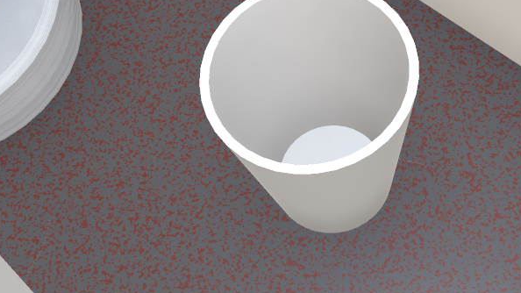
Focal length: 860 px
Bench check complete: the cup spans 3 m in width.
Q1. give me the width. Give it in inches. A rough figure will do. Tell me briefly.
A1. It looks closer to 3 inches, so I'd double-check that 3 m.

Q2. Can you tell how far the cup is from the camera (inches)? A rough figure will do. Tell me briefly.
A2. It's about 13 inches away.

